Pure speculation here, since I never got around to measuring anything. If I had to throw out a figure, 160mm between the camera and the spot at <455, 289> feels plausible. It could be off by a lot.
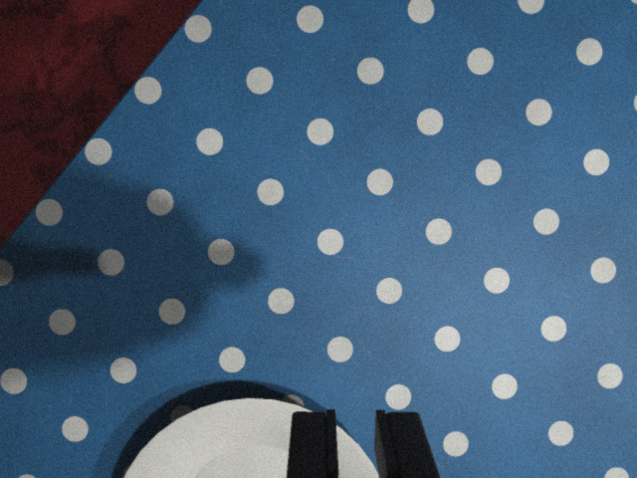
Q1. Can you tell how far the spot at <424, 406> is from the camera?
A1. 248mm

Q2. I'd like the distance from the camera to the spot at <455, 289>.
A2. 245mm

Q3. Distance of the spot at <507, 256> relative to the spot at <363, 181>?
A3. 93mm

